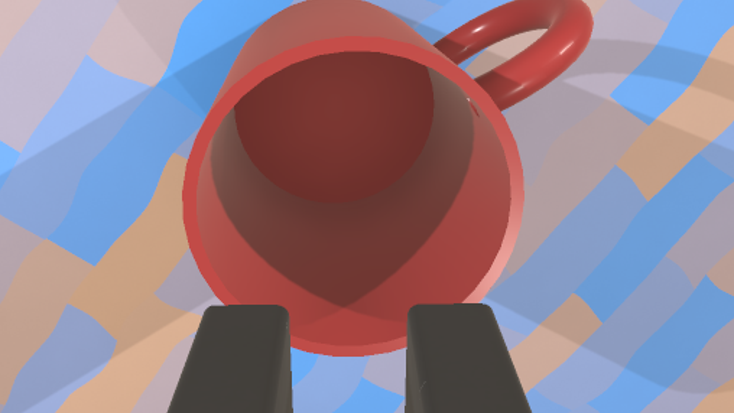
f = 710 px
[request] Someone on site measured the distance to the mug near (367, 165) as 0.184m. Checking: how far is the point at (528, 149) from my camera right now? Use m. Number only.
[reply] 0.19
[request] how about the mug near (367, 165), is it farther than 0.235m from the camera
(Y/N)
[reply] N
